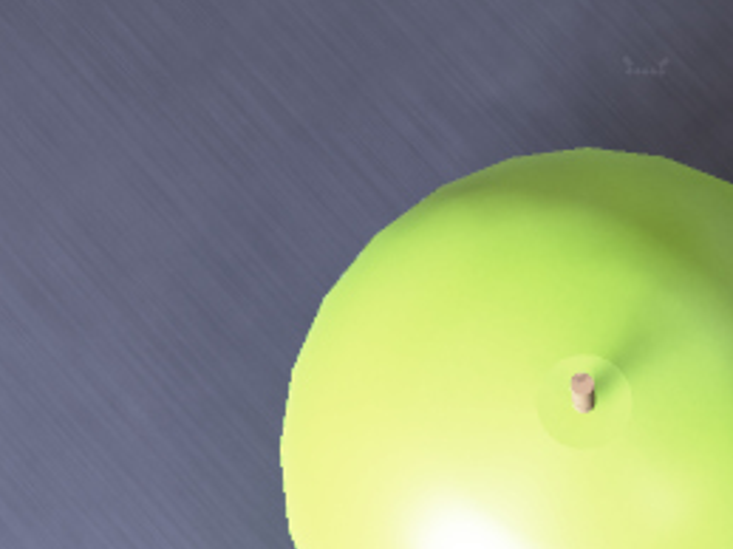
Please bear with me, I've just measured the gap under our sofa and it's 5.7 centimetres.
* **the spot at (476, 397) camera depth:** 35 centimetres.
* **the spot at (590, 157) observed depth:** 37 centimetres.
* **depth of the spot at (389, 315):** 35 centimetres.
